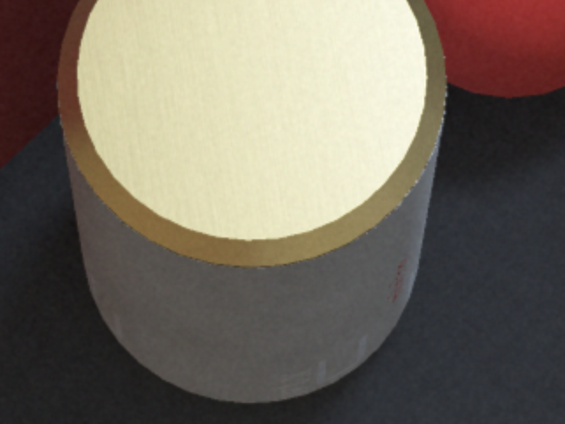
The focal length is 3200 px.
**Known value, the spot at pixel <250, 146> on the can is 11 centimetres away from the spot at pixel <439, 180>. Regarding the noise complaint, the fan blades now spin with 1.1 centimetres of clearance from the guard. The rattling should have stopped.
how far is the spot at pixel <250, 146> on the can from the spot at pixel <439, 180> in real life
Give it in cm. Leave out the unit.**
11

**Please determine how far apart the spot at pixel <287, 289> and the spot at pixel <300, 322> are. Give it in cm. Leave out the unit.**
2.3

